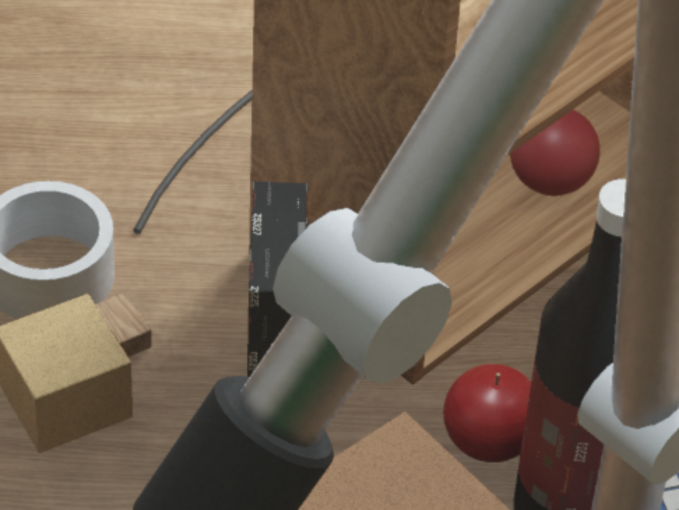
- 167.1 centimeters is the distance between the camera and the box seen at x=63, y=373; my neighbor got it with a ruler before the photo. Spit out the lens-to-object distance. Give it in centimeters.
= 167.1
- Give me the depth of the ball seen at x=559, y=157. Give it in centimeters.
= 182.1
